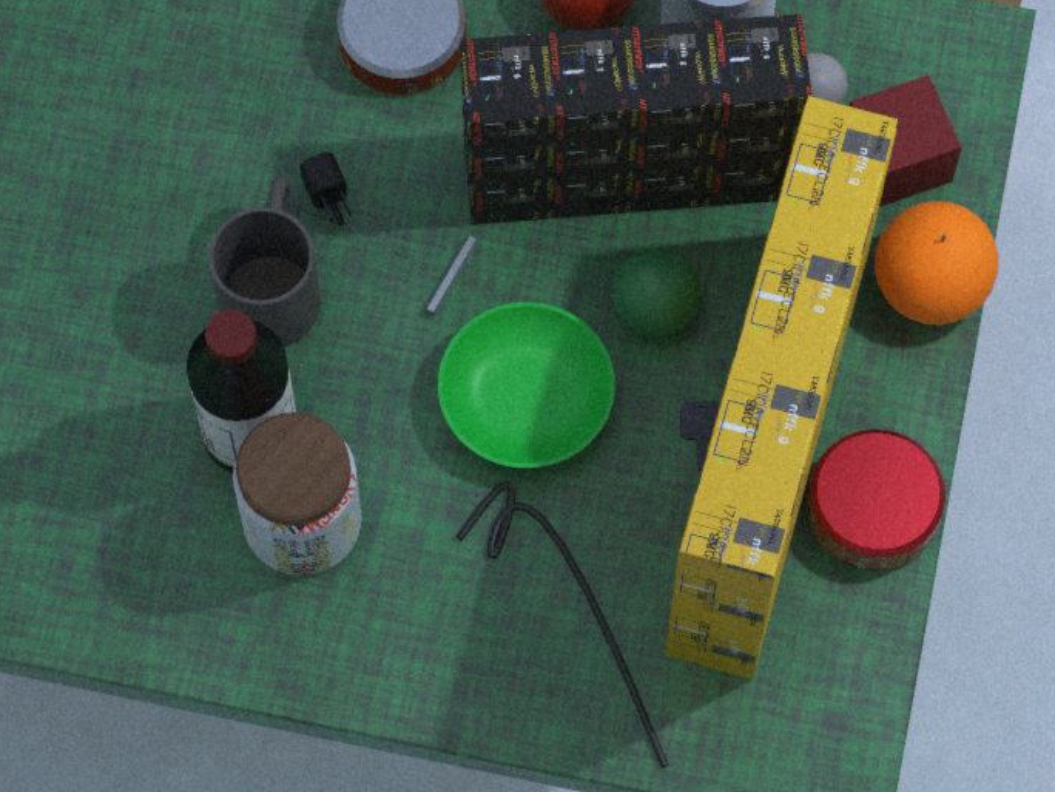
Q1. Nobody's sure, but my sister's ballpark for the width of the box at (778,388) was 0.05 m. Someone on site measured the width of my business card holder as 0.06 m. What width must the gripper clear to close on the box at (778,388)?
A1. The span of the box at (778,388) from edge to edge is 0.06 m.

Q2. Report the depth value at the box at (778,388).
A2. The camera is separated from the box at (778,388) by 2.09 m.

